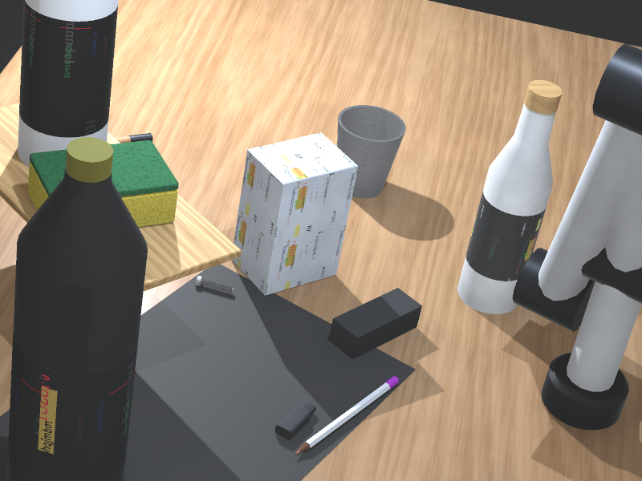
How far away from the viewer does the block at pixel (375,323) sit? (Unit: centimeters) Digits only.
132.2
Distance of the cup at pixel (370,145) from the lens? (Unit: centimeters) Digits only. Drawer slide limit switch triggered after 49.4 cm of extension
148.1
